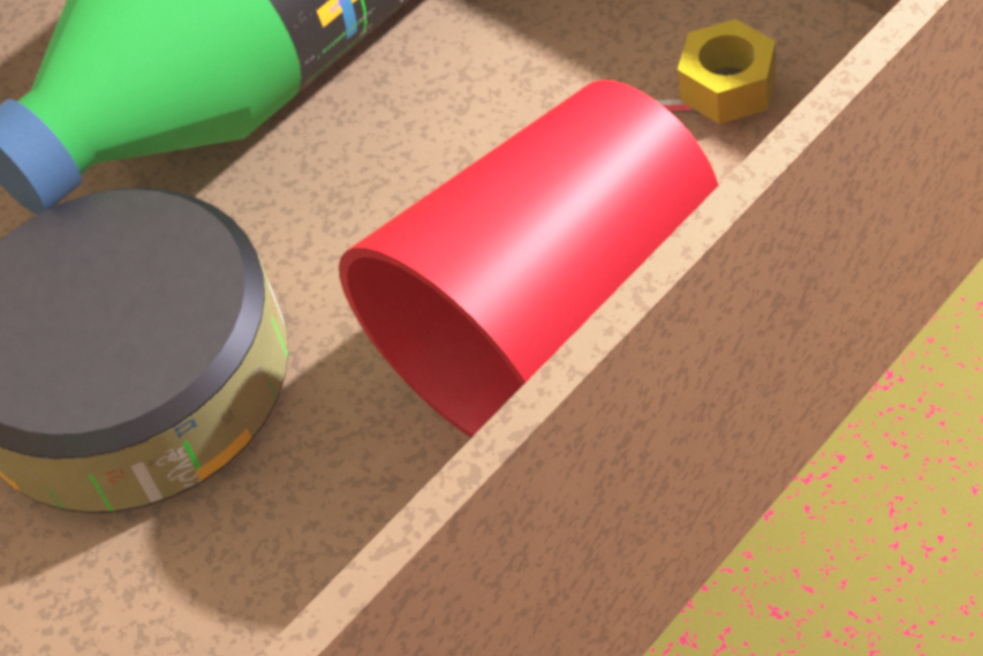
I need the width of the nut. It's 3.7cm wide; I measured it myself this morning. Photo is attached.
3.7cm
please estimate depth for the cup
56.8cm
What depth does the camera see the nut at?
71.5cm
